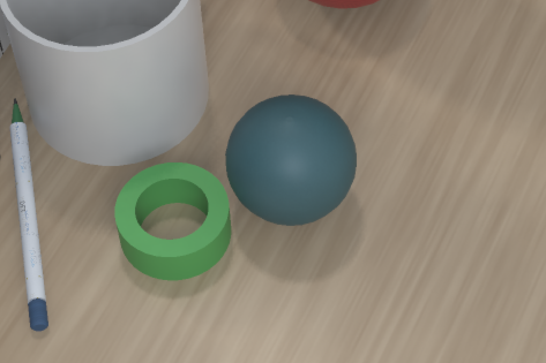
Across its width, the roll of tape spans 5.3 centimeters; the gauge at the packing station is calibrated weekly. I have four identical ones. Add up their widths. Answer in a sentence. Going by the figure you gave, it's 21.2 centimeters.
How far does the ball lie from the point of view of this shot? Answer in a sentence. That's 61.8 centimeters.
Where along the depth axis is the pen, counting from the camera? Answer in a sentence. The camera is 66.5 centimeters from the pen.
